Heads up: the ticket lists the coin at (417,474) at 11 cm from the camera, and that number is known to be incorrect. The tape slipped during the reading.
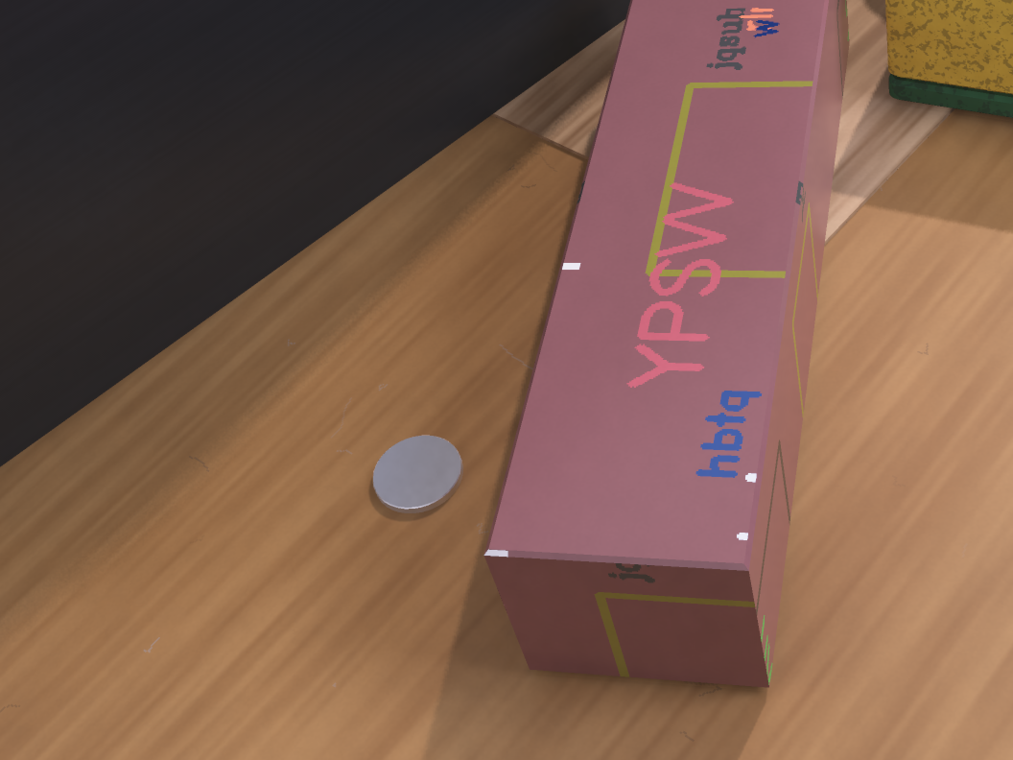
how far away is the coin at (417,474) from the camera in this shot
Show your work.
Real size ≈ 1.8 cm
Opposite edges: (376, 492), (459, 456)
Size in the image = √((459 - 376)² + (492 - 456)²) = 90 px
Focal length ≈ 1590 px
Depth = focal length × real size / size in the image = 1590 × 1.8 / 90 = 31.8 cm
